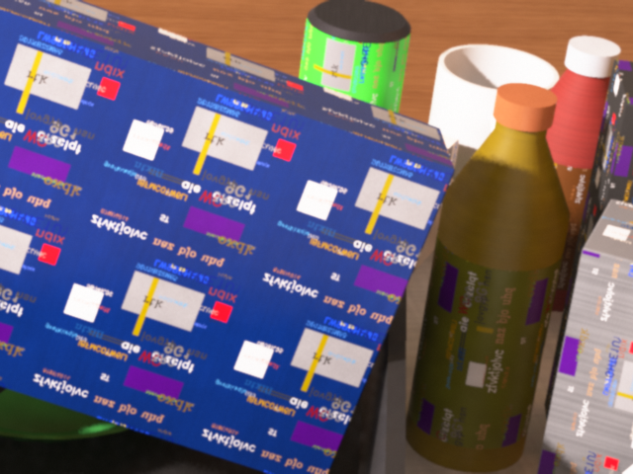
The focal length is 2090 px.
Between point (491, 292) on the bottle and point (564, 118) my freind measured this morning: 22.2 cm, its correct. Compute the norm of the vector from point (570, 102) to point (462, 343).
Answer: 23.4 cm
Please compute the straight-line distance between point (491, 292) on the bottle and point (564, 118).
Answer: 22.2 cm
